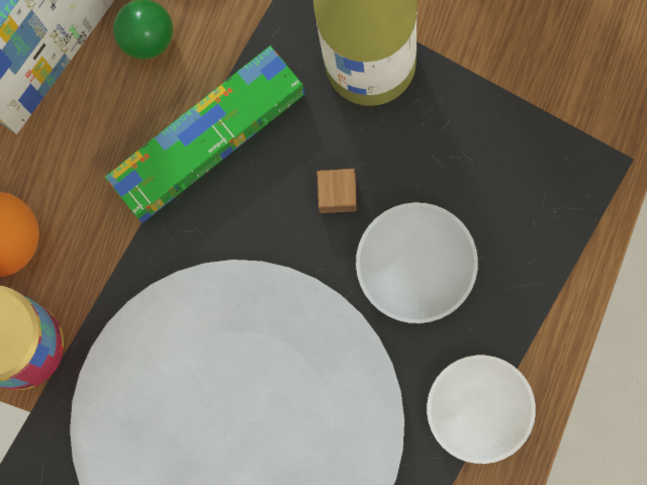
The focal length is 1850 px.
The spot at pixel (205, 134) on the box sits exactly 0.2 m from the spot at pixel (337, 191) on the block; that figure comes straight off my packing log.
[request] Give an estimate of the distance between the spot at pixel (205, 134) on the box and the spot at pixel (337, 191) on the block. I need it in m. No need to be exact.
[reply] 0.2 m
